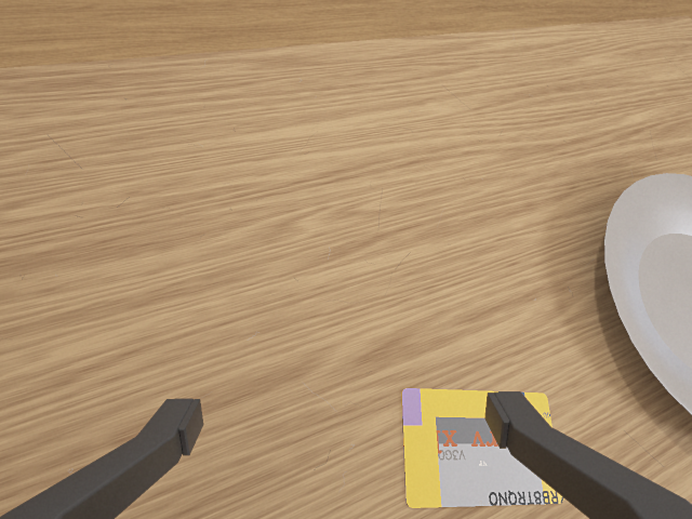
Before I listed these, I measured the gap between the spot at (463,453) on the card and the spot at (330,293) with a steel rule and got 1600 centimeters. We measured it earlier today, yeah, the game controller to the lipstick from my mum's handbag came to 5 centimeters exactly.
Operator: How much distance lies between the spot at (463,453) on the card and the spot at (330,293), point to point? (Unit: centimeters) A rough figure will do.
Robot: About 11 centimeters, going by the photo. Is 1600 centimeters a typo?
